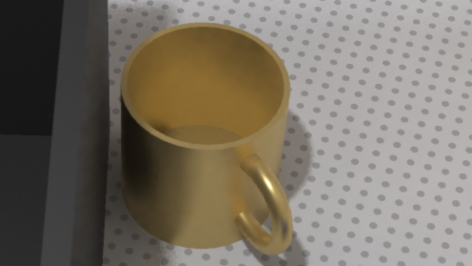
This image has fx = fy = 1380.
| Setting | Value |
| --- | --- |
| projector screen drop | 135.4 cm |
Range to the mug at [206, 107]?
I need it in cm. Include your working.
Actual size ≈ 8.0 cm
Edges: (121, 138), (284, 138)
Size in the image = 284 − 121 = 163 px
Depth = focal length × actual size ÷ size in the image = 1380 × 8.0 ÷ 163 = 67.7 cm
